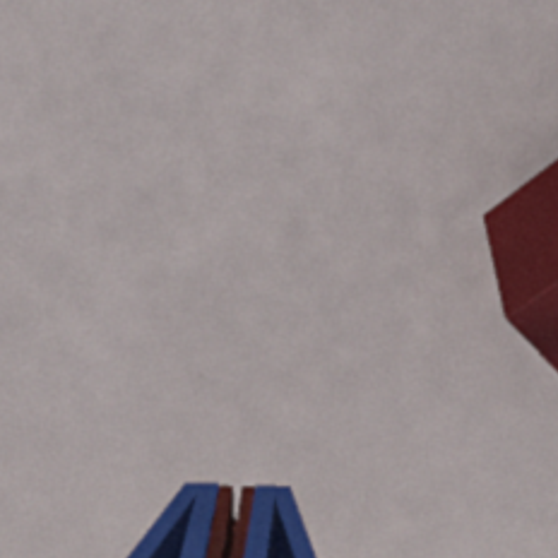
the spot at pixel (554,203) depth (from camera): 14.7 cm
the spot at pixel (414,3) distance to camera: 14.6 cm
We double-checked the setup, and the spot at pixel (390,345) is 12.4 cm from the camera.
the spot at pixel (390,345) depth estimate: 12.4 cm
